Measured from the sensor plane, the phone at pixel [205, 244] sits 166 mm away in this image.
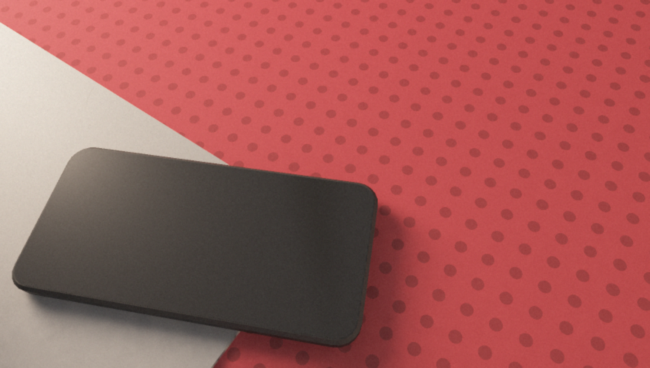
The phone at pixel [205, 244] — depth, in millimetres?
166
